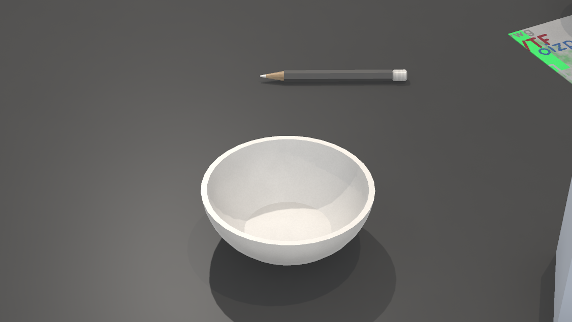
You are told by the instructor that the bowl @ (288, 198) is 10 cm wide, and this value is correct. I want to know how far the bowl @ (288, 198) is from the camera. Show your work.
Actual span ~ 10.0 cm (from the question)
Opposite edges: (202, 200), (373, 200)
Span in pixels = 373 - 202 = 171 px
Focal length ~ 1130 px
Depth = focal length * actual span / span in pixels = 1130 * 10.0 / 171 = 66.1 cm
